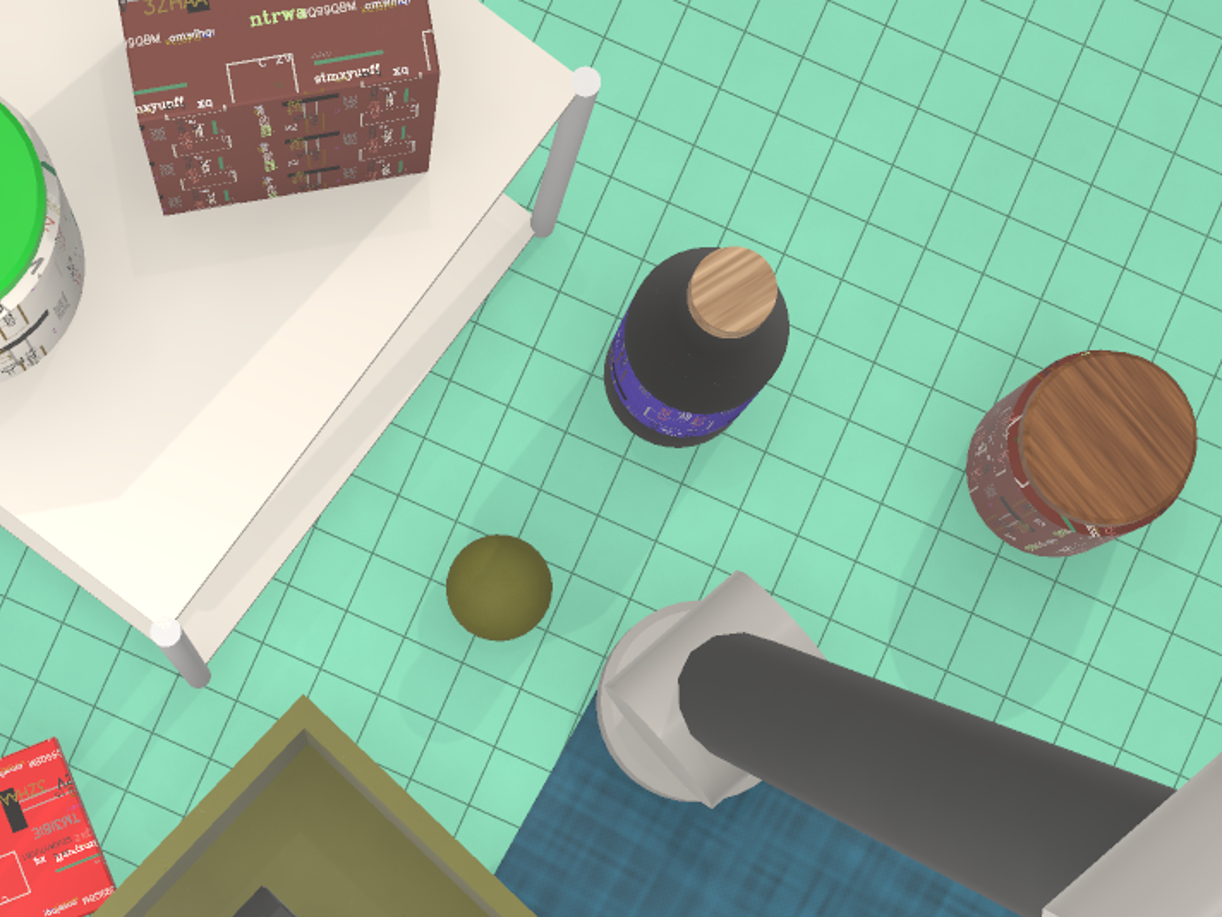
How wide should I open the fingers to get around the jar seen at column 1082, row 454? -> About 0.2 feet
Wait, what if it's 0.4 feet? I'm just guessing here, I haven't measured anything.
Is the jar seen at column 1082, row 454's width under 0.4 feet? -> Yes
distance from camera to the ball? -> About 5 feet
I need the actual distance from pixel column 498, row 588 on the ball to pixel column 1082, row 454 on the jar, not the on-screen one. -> About 0.8 feet
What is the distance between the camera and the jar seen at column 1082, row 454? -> About 4.7 feet
